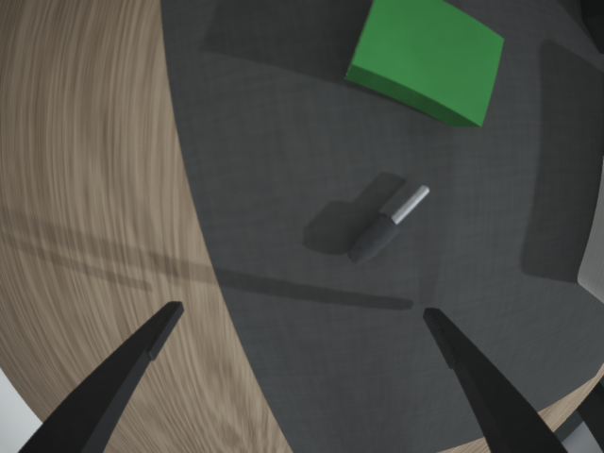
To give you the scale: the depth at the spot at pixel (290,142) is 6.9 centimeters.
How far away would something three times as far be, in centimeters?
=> 20.7
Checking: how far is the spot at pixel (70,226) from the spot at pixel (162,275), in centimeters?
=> 4.9
